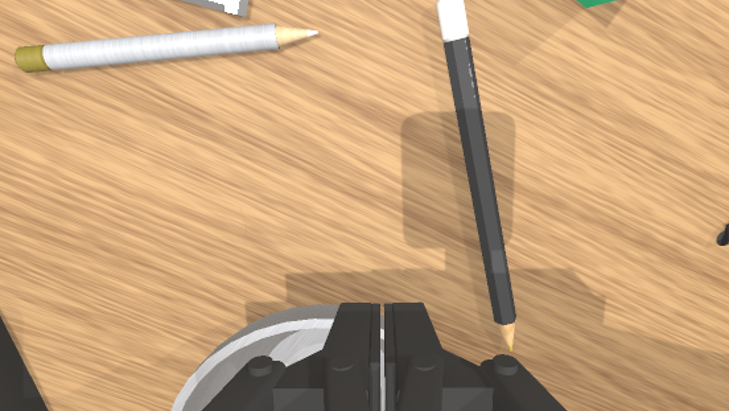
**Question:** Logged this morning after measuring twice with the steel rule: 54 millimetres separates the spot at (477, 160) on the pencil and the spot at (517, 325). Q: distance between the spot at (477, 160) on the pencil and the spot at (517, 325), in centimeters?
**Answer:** 5.4 cm

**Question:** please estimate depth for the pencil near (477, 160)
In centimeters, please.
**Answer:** 11.9 cm

